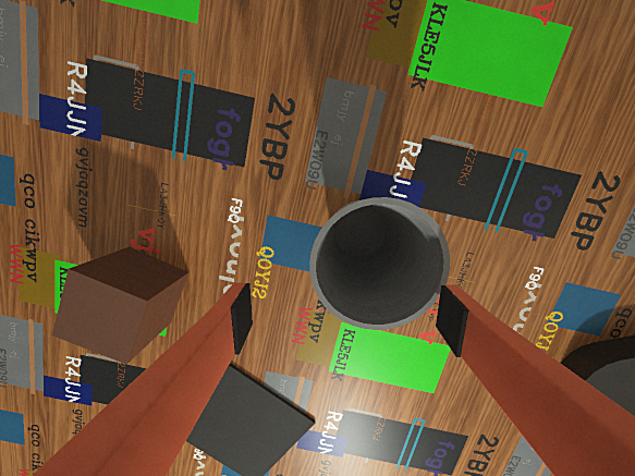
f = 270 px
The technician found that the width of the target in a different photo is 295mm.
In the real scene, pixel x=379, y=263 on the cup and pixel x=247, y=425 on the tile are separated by 207mm, point to point.
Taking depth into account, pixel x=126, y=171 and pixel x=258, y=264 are 125mm apart.
